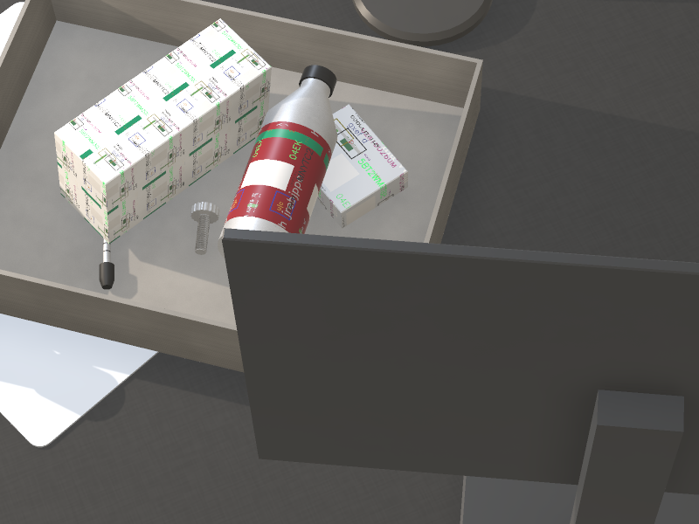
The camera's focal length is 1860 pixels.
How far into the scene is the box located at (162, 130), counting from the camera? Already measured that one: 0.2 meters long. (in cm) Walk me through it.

Physical span = 20.0 cm (your figure)
Edge pixels: (67, 199), (261, 58)
Span in the image = sqrt((261 - 67)^2 + (199 - 58)^2) = 240 px
Distance from the camera = focal length * physical span / span in the image = 1860 * 20.0 / 240 = 155.0 cm
